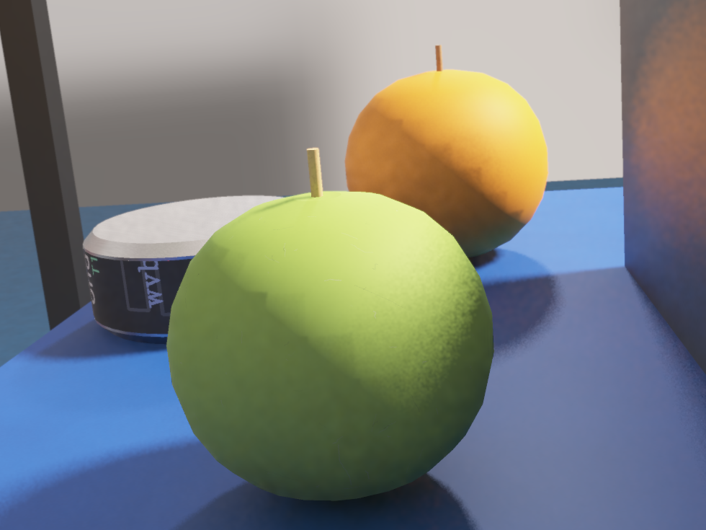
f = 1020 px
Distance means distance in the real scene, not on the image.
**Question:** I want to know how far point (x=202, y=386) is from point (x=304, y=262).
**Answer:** approx 3.3 centimeters

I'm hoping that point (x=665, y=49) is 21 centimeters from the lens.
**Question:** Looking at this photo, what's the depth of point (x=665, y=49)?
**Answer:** Close to 30 centimeters.

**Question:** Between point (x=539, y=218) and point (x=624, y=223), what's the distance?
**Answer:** About 9.8 centimeters apart.

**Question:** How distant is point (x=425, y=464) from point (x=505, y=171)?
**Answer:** 19.3 centimeters

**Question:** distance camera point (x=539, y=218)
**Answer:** I'd estimate 47.9 centimeters.

